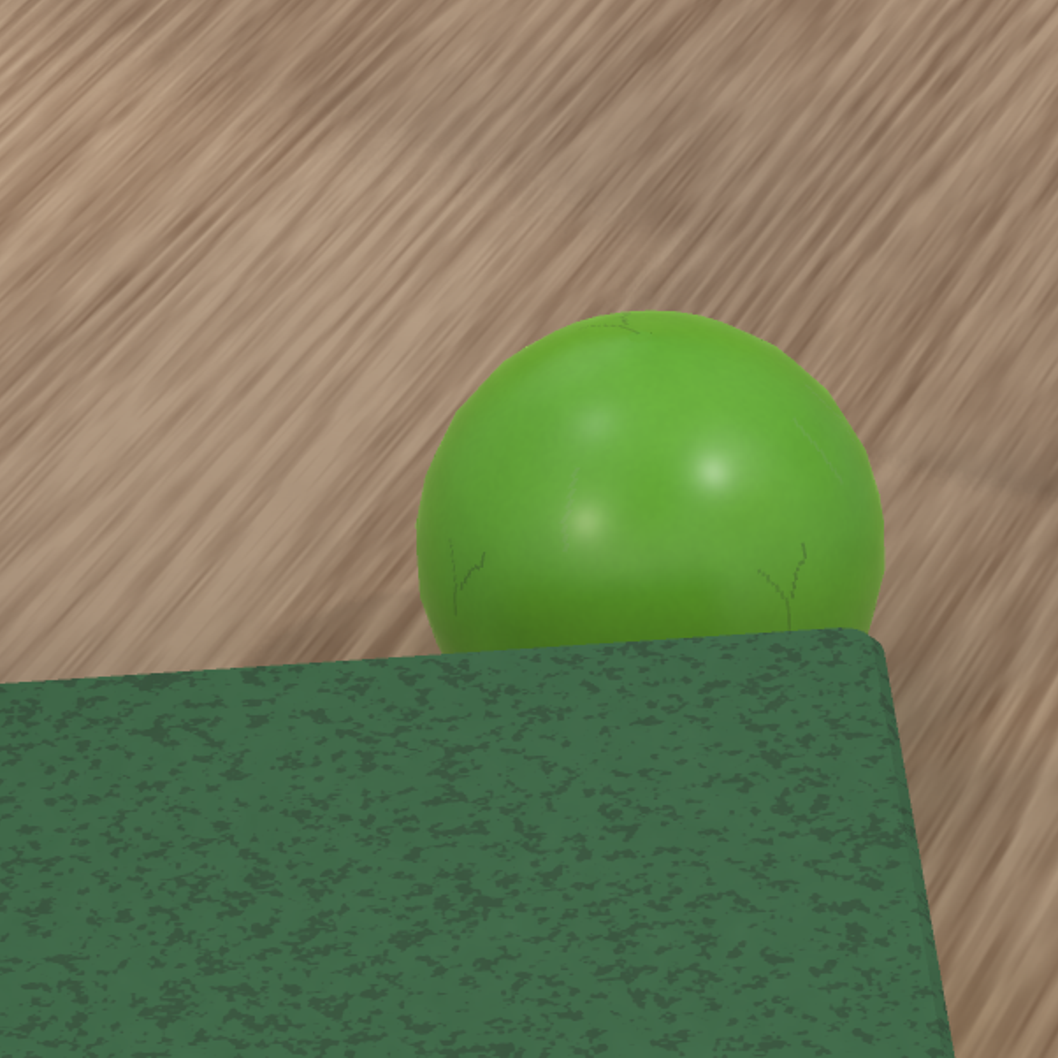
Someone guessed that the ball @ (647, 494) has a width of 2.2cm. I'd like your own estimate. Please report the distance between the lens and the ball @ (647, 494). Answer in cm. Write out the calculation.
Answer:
Real size: about 4.0 cm
Opposite edges: (424, 487), (870, 466)
Size in the image = sqrt((870 - 424)^2 + (487 - 466)^2) = 446 px
Focal length: about 6040 px
Depth = focal length * real size / size in the image = 6040 * 4.0 / 446 = 54.2 cm
